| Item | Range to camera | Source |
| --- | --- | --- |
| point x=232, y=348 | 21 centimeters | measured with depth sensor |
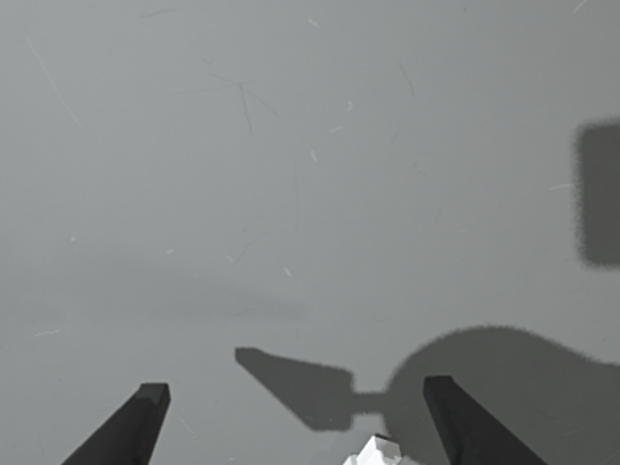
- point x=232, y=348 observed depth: 21 centimeters
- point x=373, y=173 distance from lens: 17 centimeters
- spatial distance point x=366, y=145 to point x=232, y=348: 12 centimeters
